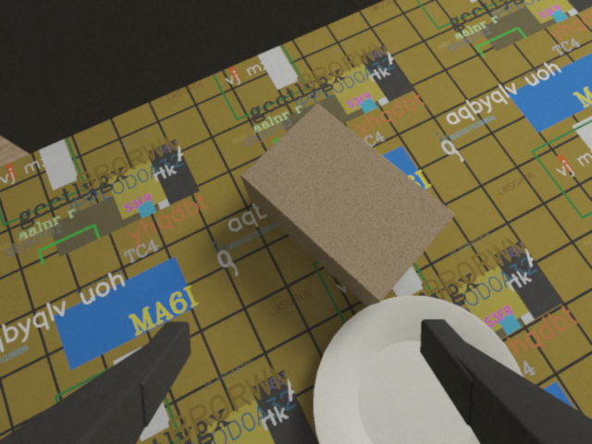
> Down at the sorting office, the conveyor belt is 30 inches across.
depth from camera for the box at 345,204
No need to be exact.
11 inches
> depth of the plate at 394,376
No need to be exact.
12 inches
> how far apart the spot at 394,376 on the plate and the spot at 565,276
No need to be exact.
7 inches
